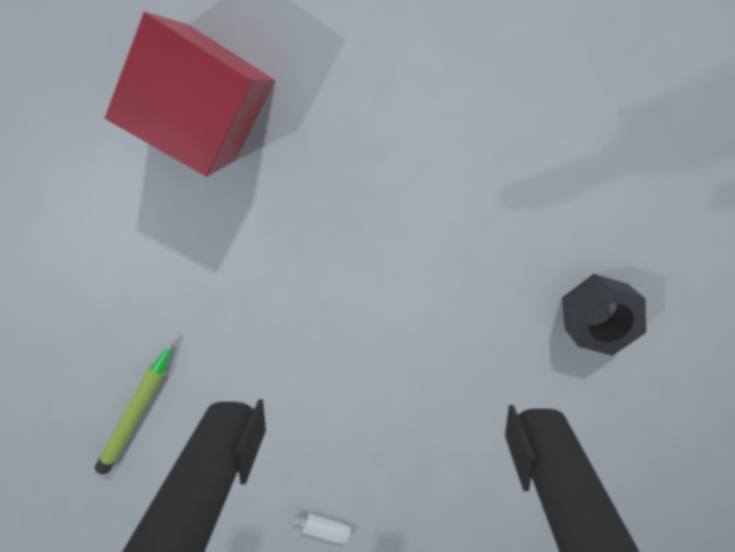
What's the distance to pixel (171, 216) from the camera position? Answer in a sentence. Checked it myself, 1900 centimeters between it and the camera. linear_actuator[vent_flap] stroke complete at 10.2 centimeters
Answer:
1900 centimeters can't be right. It looks like about 21.4 centimeters.
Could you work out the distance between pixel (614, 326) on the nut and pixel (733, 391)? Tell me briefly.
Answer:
About 8.9 centimeters.
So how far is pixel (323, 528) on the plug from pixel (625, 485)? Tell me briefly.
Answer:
Close to 18.4 centimeters.
